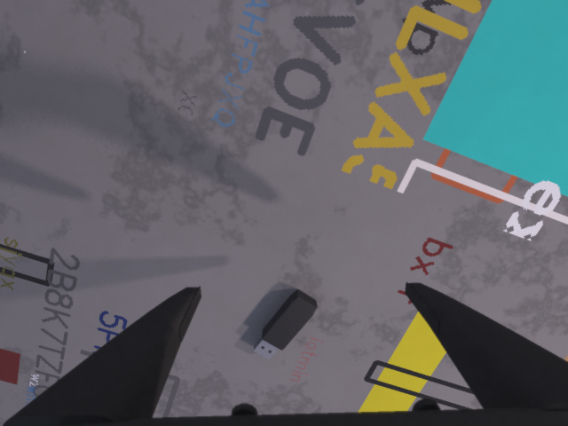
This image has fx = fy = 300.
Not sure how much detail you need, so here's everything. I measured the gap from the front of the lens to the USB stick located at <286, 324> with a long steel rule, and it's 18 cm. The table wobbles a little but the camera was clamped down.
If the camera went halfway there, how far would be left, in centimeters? That comes to 9 cm.
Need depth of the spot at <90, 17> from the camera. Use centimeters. The spot at <90, 17> is at a depth of 13.9 cm.
